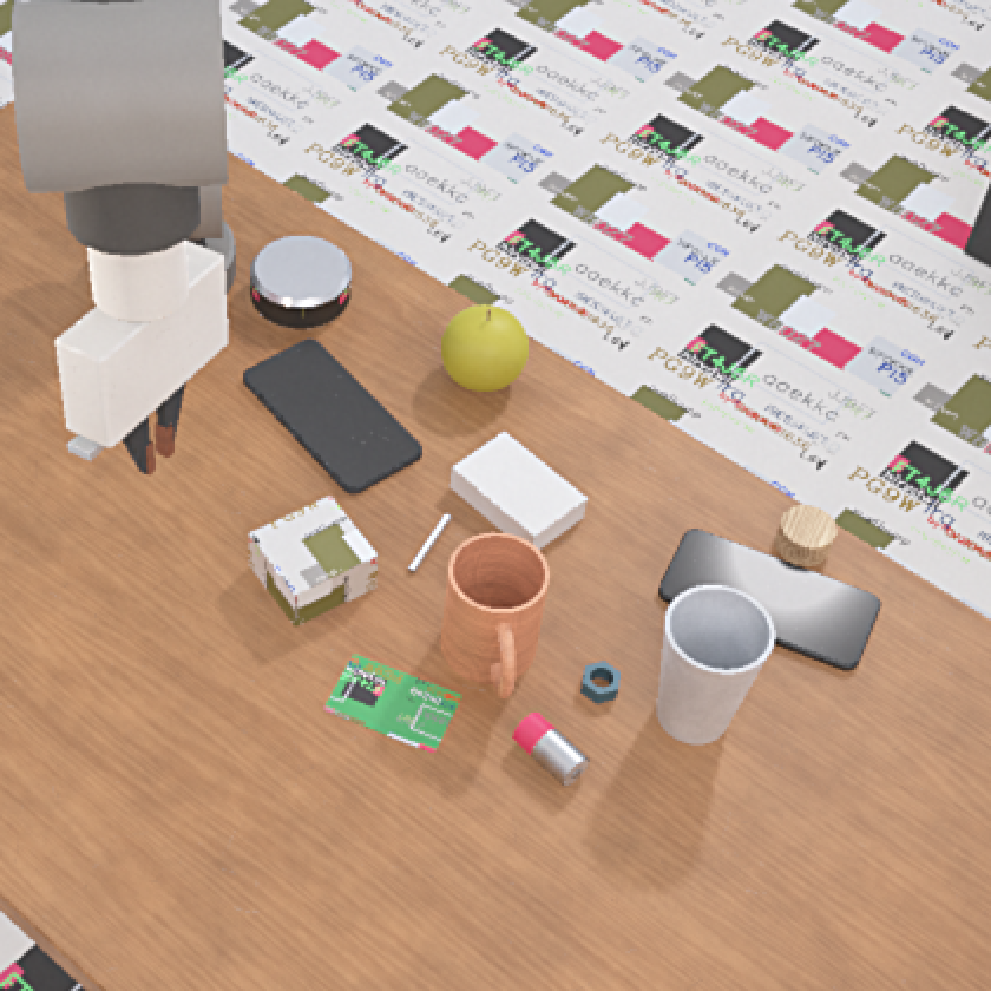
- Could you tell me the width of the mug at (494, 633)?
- about 0.2 feet
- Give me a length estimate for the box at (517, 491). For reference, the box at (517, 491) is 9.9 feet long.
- About 0.3 feet, going by the photo. Is 9.9 feet a typo?
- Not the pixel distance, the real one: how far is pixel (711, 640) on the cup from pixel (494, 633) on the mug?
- about 0.5 feet
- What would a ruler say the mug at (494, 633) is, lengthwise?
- about 0.4 feet
